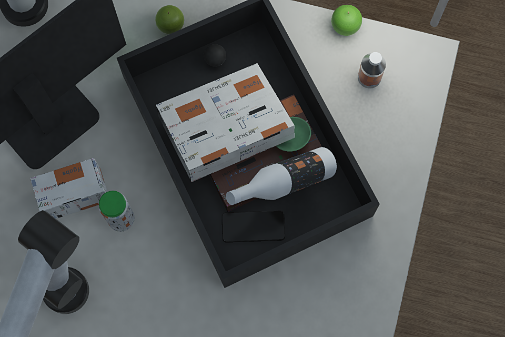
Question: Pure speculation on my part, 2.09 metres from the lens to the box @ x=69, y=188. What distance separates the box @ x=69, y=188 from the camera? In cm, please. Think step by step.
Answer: Real size ≈ 16.2 cm
Opposite edges: (36, 200), (103, 179)
Size in pixels = sqrt((103 - 36)^2 + (200 - 179)^2) = 70 px
Focal length ≈ 910 px
Distance = focal length * real size / size in pixels = 910 * 16.2 / 70 = 210.6 cm
